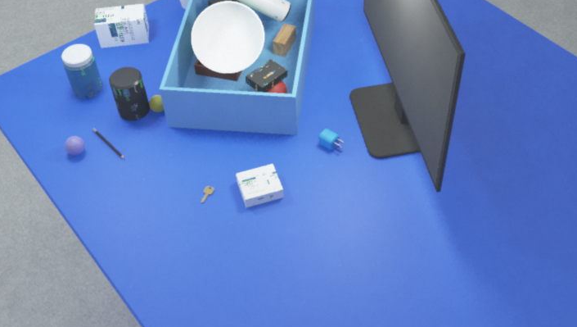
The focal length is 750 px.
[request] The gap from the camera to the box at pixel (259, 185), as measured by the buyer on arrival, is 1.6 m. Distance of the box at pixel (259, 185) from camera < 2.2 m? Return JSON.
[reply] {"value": true}
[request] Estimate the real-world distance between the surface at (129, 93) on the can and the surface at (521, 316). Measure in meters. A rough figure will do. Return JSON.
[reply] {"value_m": 1}
